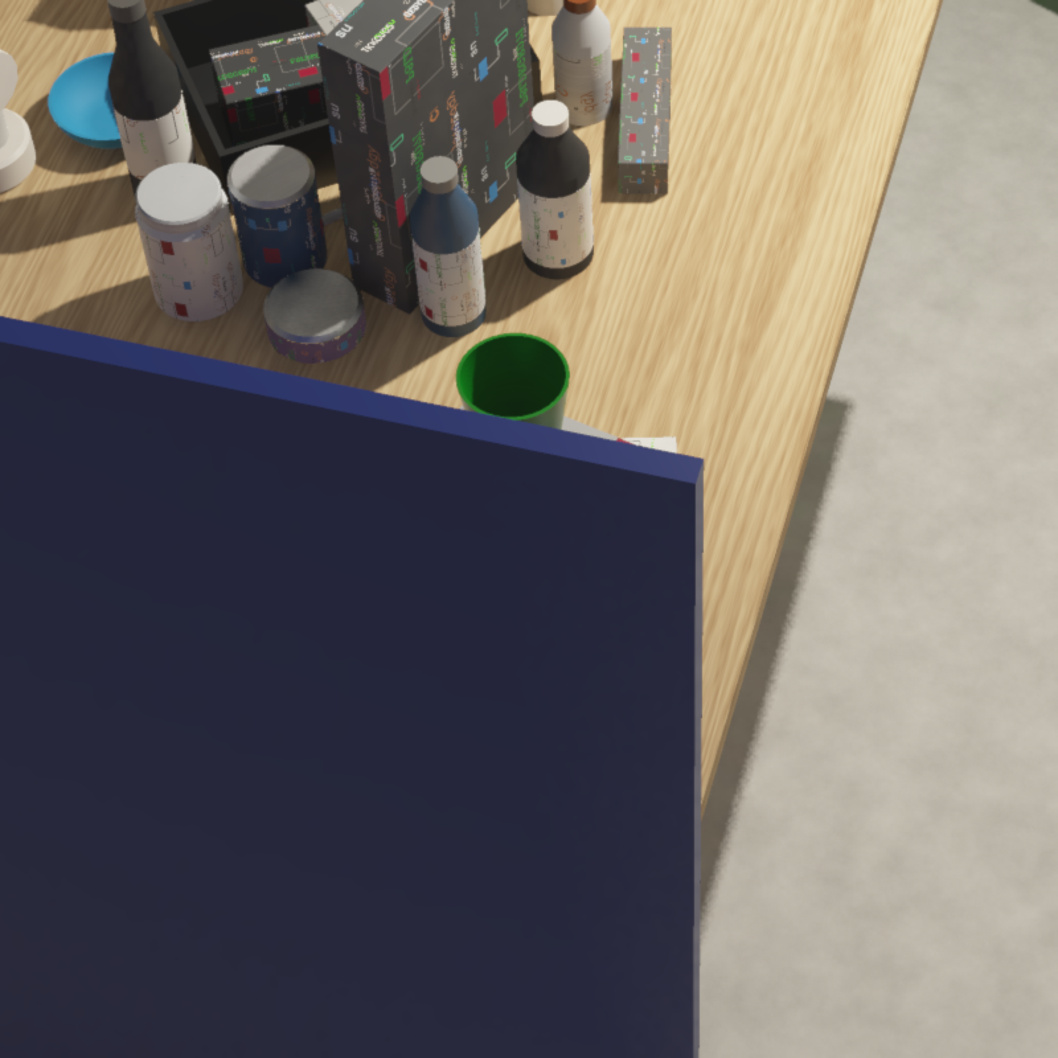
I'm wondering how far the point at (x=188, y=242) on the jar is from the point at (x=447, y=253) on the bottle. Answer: Straight line: 0.22 m.
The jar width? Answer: roughly 0.07 m
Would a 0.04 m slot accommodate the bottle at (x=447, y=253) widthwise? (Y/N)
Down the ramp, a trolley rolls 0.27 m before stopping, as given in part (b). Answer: N
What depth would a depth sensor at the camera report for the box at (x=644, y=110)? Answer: It's roughly 2.43 m from the lens.
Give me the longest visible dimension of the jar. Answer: 0.14 m, roughly.
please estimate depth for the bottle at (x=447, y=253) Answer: 2.24 m.
